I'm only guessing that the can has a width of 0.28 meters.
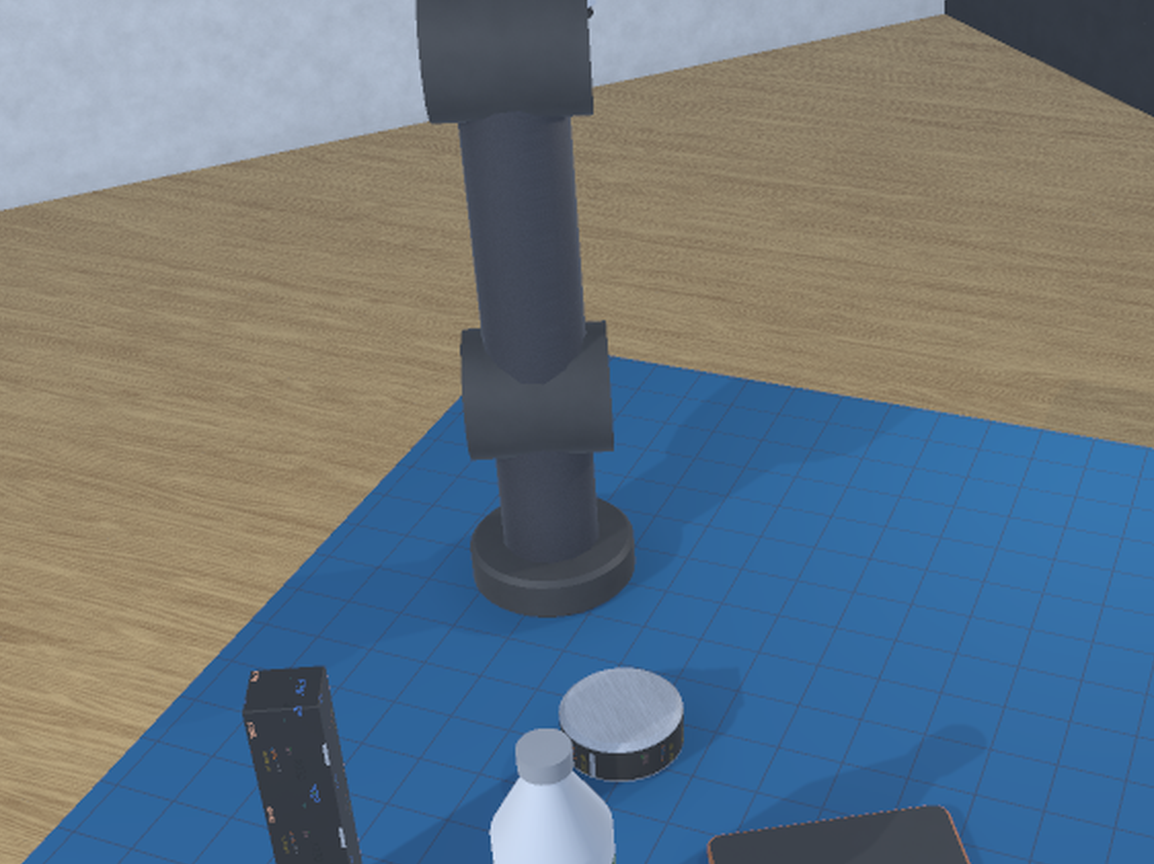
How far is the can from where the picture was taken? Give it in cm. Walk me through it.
Physical size ≈ 8.2 cm
Edge pixels: (561, 724), (682, 724)
Size in pixels = 682 - 561 = 121 px
Focal length ≈ 1700 px
Distance = focal length × physical size / size in pixels = 1700 × 8.2 / 121 = 115.2 cm
